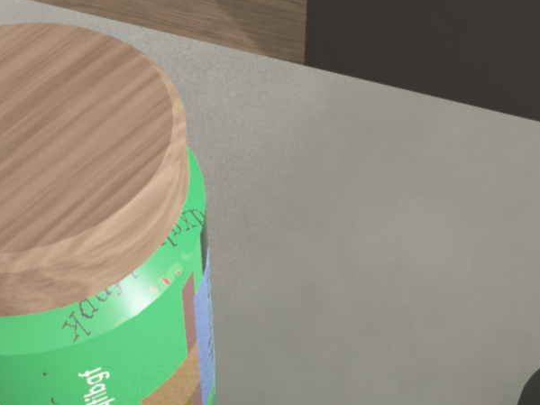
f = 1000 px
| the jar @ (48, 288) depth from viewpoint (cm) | 14.8 |
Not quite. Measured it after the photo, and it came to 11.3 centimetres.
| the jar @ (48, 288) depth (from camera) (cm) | 11.3 |
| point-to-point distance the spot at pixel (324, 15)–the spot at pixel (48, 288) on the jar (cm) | 103.8 |
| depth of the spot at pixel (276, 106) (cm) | 28.8 |
